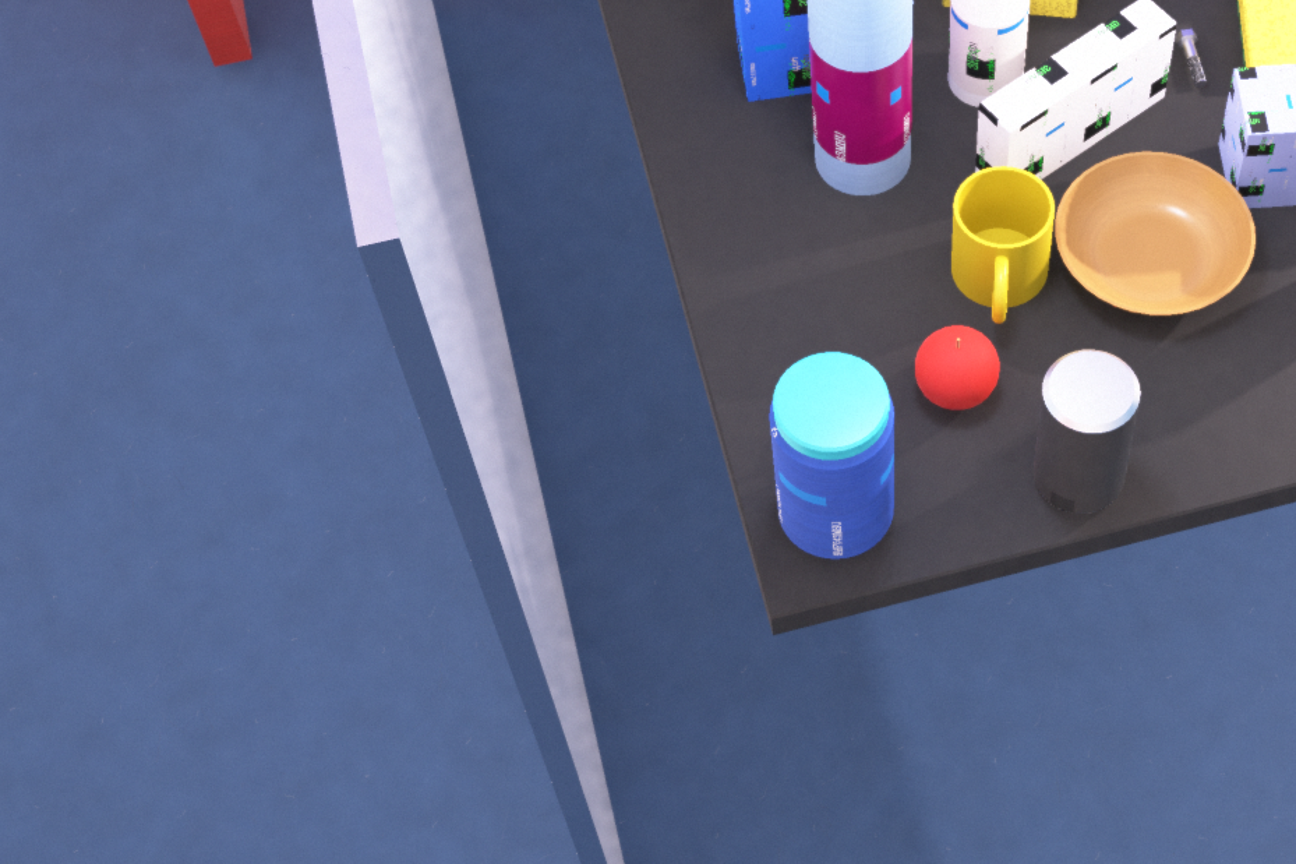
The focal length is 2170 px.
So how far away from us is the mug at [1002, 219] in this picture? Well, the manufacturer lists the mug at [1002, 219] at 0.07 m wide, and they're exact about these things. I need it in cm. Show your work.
True size ≈ 7.0 cm (as stated)
Edges: (953, 239), (1050, 249)
Size in the image = sqrt((1050 - 953)^2 + (249 - 239)^2) = 98 px
Distance from the camera = focal length * true size / size in the image = 2170 * 7.0 / 98 = 155.0 cm
